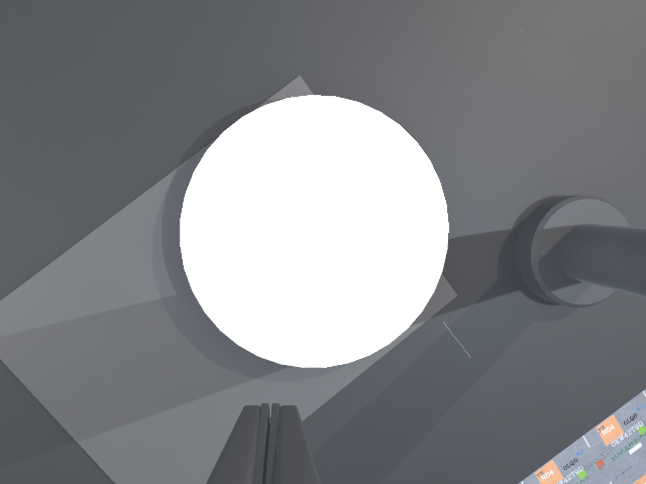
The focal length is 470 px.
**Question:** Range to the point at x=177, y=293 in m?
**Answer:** About 0.341 meters.

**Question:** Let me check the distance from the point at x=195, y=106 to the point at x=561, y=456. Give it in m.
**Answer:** About 1.649 meters.

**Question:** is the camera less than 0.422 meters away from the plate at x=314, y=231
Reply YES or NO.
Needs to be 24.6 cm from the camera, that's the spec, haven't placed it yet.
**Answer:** YES.

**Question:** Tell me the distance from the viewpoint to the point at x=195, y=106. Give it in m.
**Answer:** About 0.335 meters.

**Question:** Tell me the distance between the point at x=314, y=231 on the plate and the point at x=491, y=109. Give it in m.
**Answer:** About 0.172 meters.

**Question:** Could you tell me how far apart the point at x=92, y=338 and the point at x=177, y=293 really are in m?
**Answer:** About 0.069 meters.

